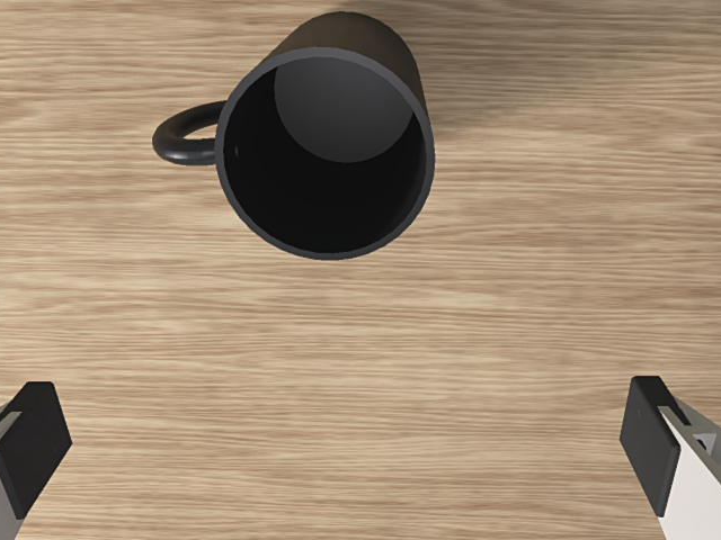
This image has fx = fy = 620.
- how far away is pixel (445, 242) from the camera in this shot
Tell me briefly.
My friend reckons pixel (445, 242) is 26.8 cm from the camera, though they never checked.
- Somewhere near 34.6 cm.
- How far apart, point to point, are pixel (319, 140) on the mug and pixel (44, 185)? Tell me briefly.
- That's roughly 15.3 cm.
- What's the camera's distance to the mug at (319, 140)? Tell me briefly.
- It's roughly 31.7 cm from the lens.
